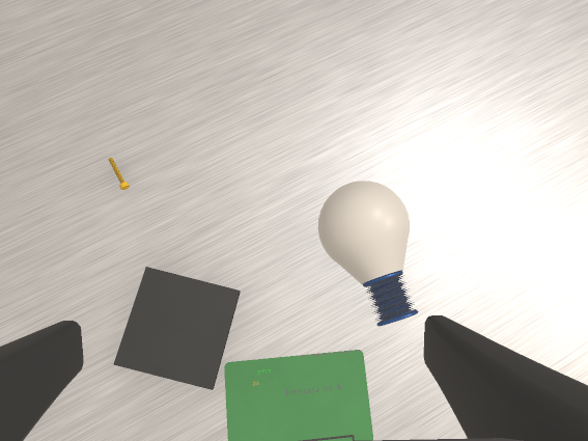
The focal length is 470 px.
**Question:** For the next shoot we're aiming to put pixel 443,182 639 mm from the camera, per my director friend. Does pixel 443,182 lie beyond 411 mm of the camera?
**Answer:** no

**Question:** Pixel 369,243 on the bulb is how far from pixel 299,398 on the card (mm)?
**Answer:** 105 mm

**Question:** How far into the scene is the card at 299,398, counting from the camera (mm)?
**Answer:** 284 mm

